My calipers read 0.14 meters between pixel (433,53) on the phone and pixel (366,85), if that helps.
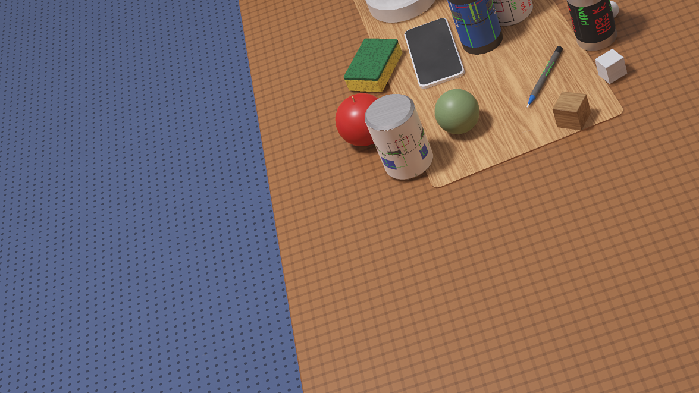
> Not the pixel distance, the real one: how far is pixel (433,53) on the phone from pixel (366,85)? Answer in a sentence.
It comes to 0.14 meters.
